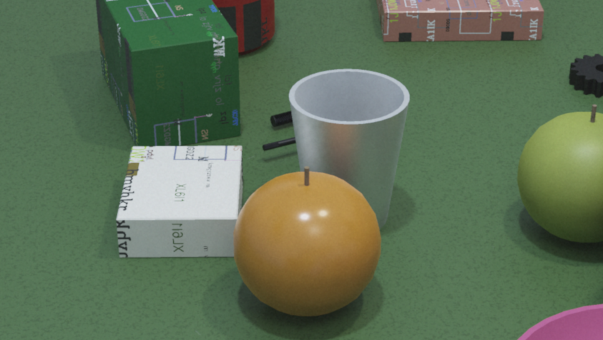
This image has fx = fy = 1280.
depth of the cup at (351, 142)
Roughly 69.9 centimetres.
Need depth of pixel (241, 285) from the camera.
I'd estimate 70 centimetres.
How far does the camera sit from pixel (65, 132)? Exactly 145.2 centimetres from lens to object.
According to the information above, 145.2 centimetres.
